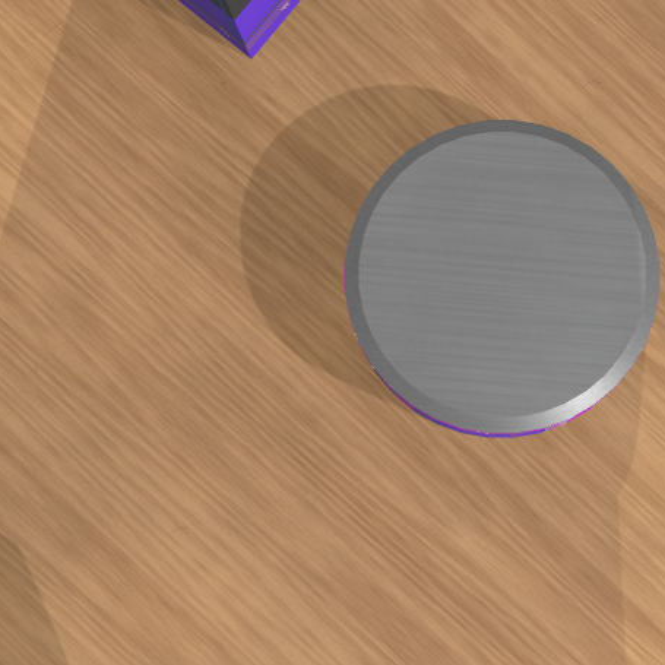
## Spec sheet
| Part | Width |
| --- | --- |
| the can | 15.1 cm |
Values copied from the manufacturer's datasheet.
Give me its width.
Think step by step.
Actual size: about 15.1 cm (your figure)
Answer: 15.1 cm
